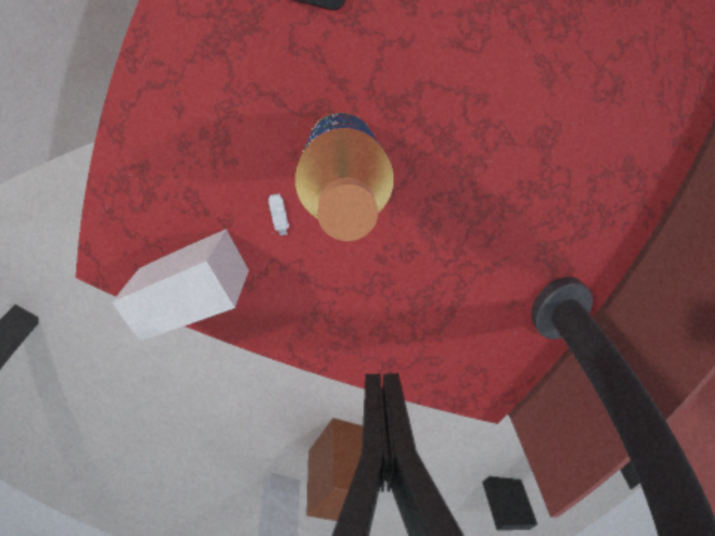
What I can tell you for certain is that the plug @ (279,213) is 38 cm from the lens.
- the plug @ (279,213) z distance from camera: 38 cm
